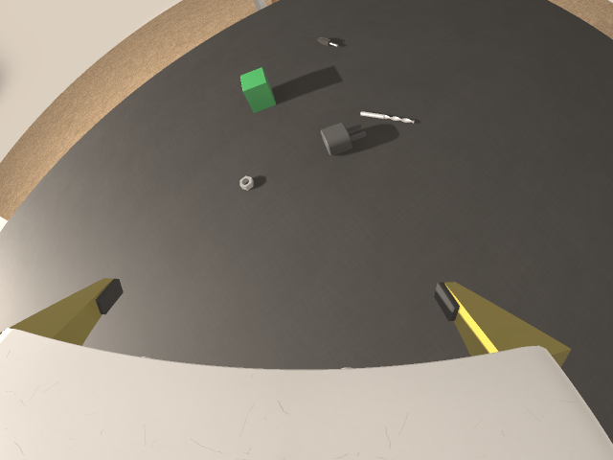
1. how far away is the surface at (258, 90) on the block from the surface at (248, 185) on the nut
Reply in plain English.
That's roughly 12.3 cm.
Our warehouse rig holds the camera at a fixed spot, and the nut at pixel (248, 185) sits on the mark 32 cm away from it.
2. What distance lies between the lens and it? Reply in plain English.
32 cm, going by the figure you gave.
